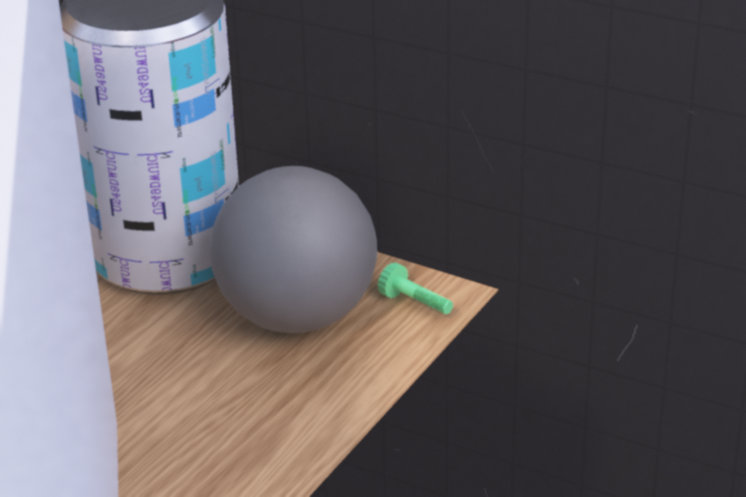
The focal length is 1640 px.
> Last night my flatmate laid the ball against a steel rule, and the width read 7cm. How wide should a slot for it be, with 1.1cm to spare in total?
8.1cm
